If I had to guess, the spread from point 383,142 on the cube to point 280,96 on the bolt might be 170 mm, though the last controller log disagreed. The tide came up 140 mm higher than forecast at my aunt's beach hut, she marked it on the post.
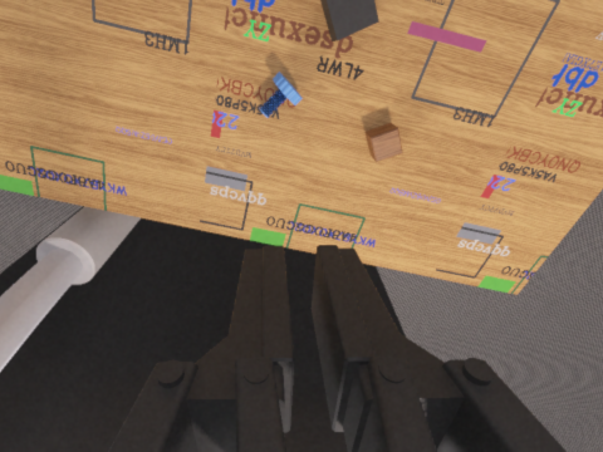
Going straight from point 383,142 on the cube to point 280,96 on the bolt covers 130 mm.
